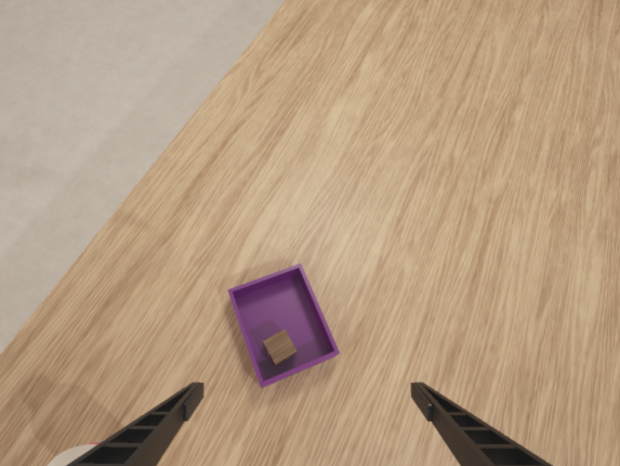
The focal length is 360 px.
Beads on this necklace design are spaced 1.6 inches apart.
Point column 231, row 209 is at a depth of 21 inches.
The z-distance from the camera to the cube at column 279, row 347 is 16.8 inches.
